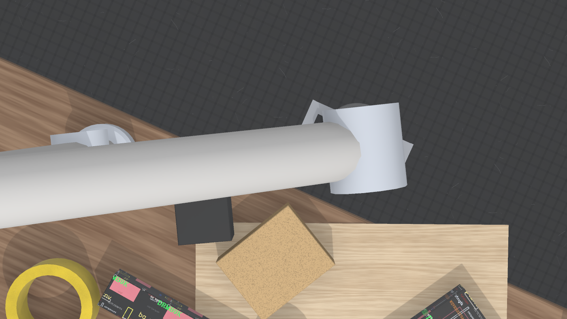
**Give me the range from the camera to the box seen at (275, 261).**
1141 millimeters

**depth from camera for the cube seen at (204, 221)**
1120 millimeters

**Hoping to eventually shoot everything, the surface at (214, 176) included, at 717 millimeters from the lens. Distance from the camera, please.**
689 millimeters

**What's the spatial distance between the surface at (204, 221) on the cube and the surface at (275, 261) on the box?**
97 millimeters

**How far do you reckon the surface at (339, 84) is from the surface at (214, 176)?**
1365 millimeters

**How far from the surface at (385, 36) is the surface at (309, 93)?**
197 millimeters

